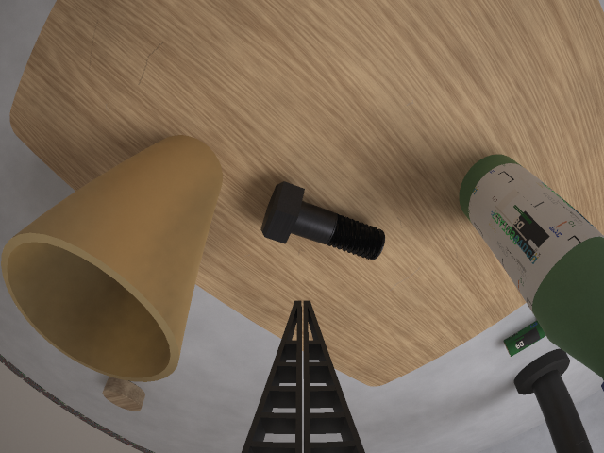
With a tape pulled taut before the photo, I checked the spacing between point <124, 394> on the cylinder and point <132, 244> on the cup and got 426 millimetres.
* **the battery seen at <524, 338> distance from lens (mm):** 301
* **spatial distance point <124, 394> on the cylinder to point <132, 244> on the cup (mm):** 426
